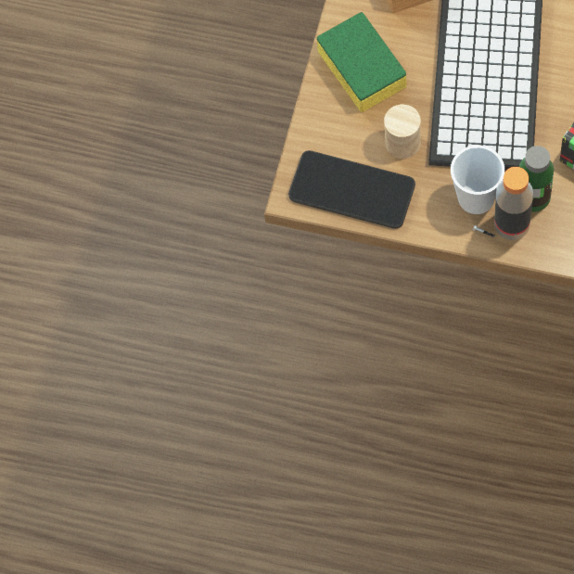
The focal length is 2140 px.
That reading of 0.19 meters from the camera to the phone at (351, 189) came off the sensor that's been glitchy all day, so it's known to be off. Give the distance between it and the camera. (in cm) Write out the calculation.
Actual size ≈ 7.0 cm
Edges: (344, 215), (358, 163)
Apparent size = √((358 − 344)² + (215 − 163)²) = 54 px
Depth = focal length × actual size / apparent size = 2140 × 7.0 / 54 = 277.4 cm
